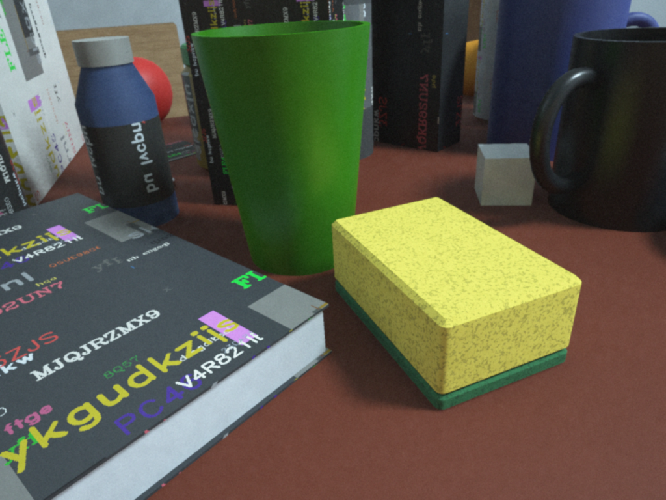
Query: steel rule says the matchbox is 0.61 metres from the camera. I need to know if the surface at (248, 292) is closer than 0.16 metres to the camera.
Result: no
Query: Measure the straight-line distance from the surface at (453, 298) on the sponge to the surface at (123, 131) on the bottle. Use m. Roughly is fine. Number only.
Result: 0.22
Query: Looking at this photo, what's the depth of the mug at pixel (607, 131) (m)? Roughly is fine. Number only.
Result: 0.26
